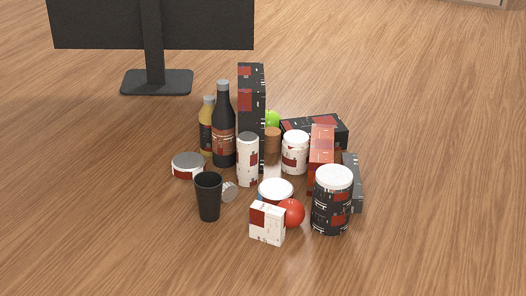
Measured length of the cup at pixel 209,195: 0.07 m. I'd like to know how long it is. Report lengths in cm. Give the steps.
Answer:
Physical span ≈ 7.0 cm (your figure)
Answer: 7.0 cm
